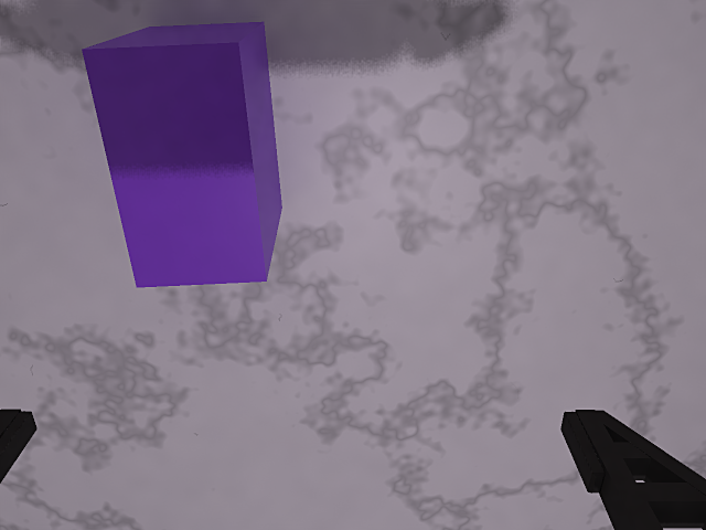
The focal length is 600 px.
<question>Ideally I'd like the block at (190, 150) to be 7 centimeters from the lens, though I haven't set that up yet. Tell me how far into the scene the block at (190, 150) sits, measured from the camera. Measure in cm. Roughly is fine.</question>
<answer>16 centimeters.</answer>
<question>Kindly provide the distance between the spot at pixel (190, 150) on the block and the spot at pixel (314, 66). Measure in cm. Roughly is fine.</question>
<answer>7 centimeters.</answer>
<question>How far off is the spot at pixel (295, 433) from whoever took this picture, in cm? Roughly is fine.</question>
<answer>28 centimeters.</answer>
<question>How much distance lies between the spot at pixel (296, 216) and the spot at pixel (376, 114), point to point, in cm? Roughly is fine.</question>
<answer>5 centimeters.</answer>
